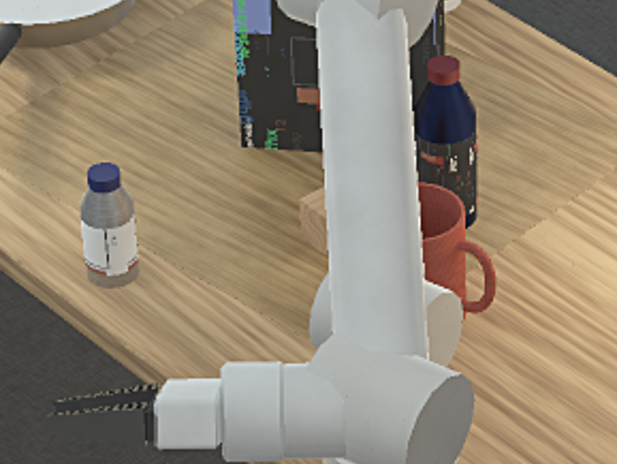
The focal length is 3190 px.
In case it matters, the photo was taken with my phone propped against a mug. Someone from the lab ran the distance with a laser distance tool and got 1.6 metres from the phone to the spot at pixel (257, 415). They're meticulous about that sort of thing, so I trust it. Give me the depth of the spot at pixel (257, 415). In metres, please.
1.6
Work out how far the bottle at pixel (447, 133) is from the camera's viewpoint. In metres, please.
2.1
